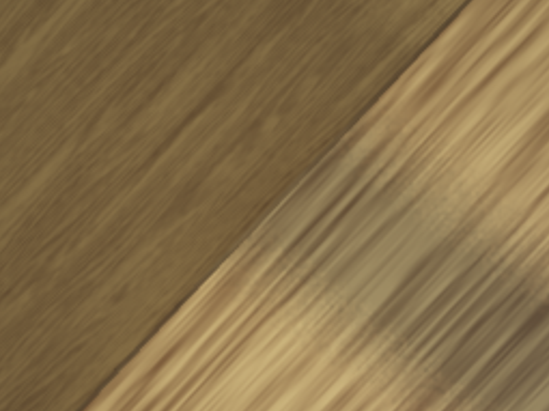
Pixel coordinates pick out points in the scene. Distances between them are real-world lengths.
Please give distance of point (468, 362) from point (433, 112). 8.4 centimeters
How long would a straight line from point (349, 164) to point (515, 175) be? 5.5 centimeters
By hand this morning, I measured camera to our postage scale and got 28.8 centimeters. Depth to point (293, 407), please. 16.7 centimeters
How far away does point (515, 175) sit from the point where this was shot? 17.9 centimeters
